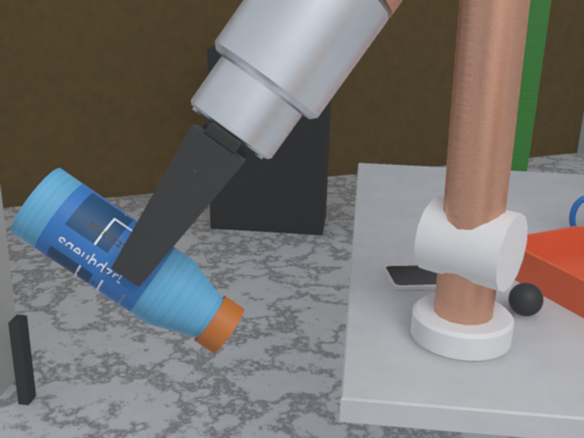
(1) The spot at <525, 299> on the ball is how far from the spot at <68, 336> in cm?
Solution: roughly 199.4 cm
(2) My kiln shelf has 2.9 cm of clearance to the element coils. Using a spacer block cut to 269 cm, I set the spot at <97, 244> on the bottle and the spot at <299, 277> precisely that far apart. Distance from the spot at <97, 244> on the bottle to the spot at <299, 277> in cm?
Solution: 269 cm
